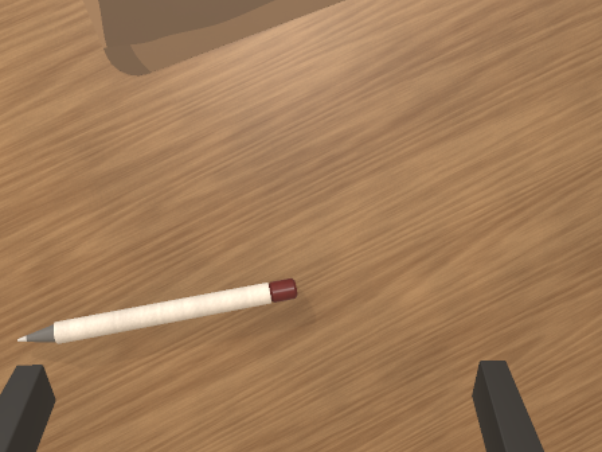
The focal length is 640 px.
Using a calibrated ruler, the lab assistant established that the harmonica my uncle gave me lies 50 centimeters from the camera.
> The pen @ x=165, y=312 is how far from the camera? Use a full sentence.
The pen @ x=165, y=312 is at a depth of 24.7 centimeters.
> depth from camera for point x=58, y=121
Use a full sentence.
The camera sees point x=58, y=121 at a depth of 23.8 centimeters.
